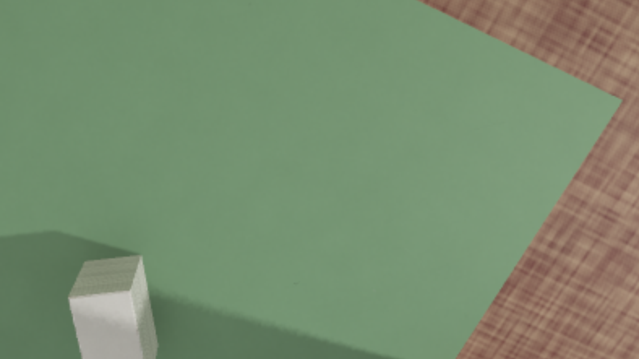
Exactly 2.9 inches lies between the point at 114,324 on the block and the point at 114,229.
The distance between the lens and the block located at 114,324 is 18.3 inches.
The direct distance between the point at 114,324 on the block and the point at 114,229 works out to 2.9 inches.
